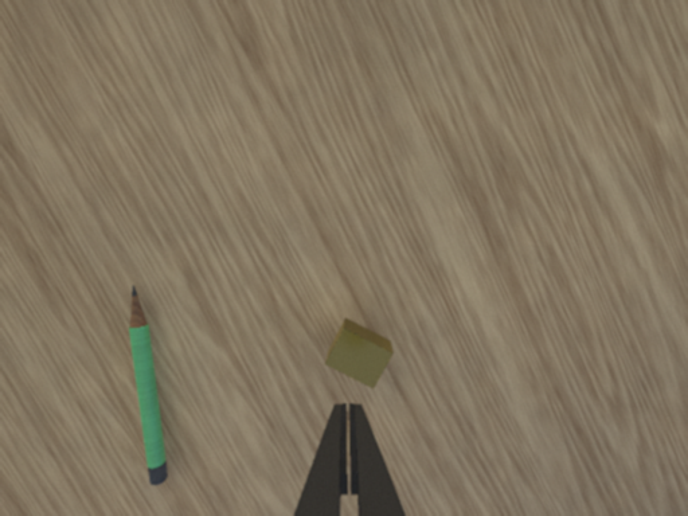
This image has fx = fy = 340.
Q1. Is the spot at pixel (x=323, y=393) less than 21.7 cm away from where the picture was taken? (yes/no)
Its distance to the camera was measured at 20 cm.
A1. yes

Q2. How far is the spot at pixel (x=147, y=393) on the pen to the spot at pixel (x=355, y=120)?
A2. 19.5 cm

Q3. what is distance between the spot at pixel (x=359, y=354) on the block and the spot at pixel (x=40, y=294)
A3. 19.4 cm

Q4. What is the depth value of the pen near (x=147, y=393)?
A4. 19.7 cm

